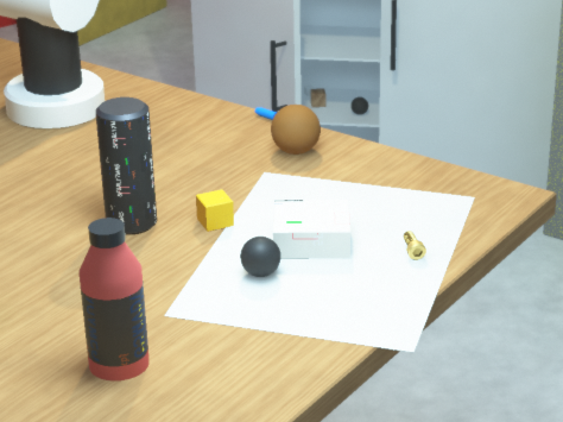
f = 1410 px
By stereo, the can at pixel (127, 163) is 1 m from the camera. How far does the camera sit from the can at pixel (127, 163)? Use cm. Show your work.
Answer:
Depth = 100.0 cm (your figure)
No estimate is needed, so the answer is 100.0 cm.
